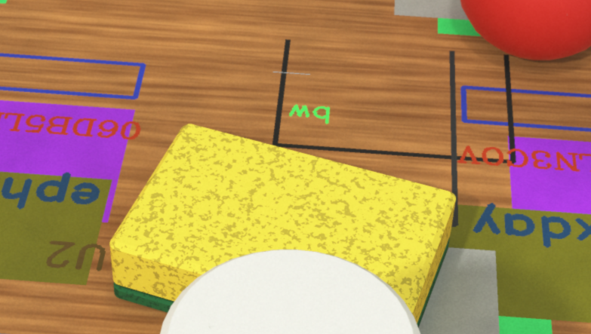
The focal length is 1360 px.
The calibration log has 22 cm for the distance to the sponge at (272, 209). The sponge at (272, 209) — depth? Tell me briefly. The scene depth at the sponge at (272, 209) is 22 cm.
